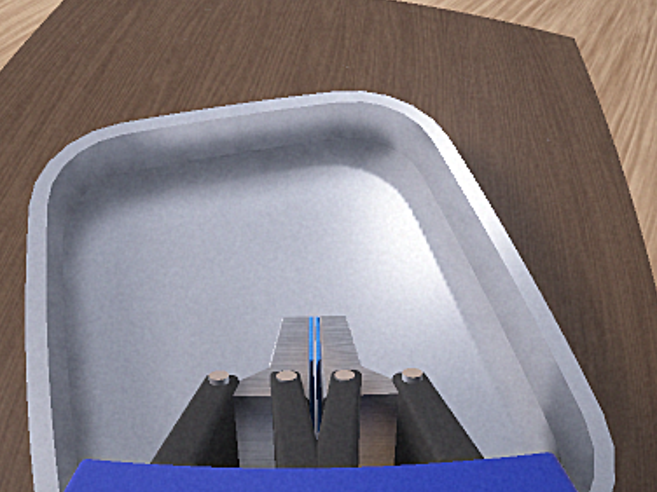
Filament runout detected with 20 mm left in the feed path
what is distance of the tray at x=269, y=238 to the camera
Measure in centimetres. 21.7
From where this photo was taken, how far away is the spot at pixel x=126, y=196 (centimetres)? 22.3
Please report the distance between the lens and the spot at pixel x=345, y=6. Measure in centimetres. 33.8
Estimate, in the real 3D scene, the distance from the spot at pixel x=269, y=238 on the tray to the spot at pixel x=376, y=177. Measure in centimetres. 5.7
